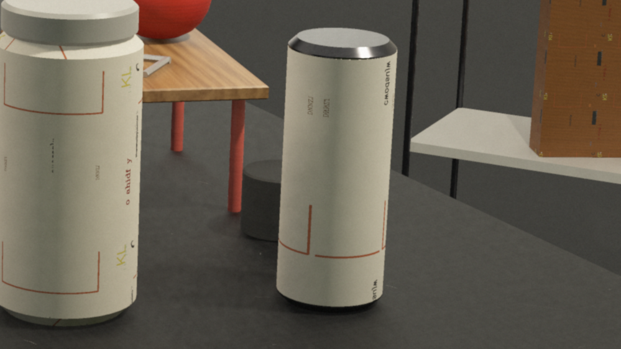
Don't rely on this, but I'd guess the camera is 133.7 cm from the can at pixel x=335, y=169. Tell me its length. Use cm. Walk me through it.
Distance from the camera ≈ 98.2 cm
Edges: (327, 312), (343, 28)
Size in the image = √((343 − 327)² + (312 − 28)²) = 284 px
Focal length ≈ 2000 px
Physical size = distance from the camera × size in the image / focal length = 98.2 × 284 / 2000 = 13.9 cm
